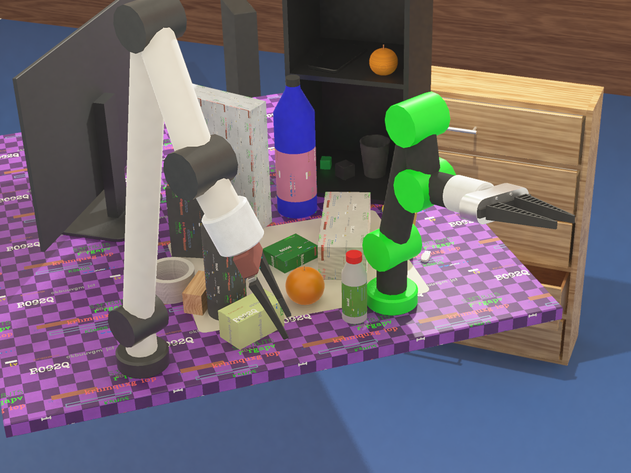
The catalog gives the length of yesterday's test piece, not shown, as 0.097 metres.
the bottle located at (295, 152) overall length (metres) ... 0.32
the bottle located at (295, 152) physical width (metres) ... 0.09
